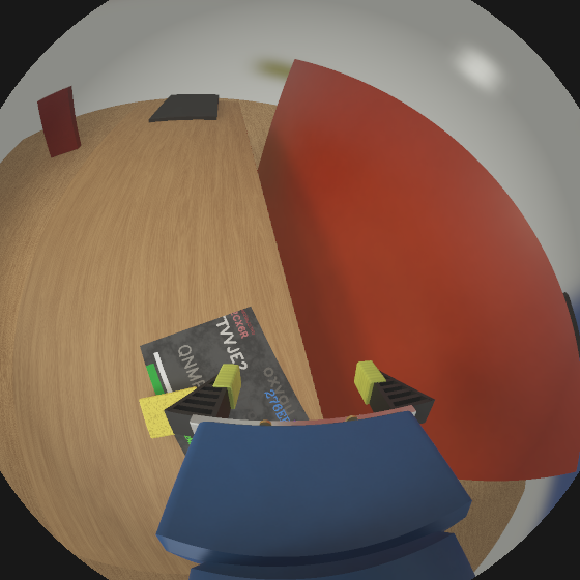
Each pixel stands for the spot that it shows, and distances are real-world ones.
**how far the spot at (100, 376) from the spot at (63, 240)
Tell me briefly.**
About 36.6 centimeters, straight-line.

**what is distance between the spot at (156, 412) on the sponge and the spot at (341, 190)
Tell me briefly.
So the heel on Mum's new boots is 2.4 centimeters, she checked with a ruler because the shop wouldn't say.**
Roughly 75.3 centimeters in a straight line.

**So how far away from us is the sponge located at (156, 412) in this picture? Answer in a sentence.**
It's roughly 23.2 centimeters from the lens.

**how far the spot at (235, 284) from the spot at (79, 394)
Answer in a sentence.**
I get 38.6 centimeters.

